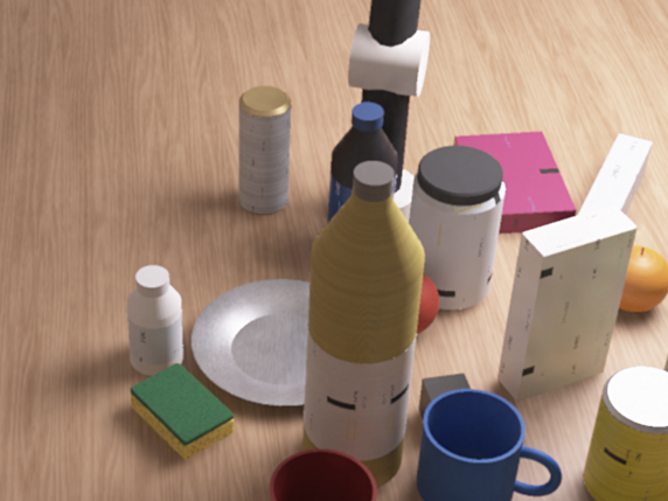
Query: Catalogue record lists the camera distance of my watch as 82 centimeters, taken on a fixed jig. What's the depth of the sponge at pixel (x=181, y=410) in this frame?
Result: 128.7 centimeters
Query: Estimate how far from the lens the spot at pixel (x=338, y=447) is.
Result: 122.6 centimeters
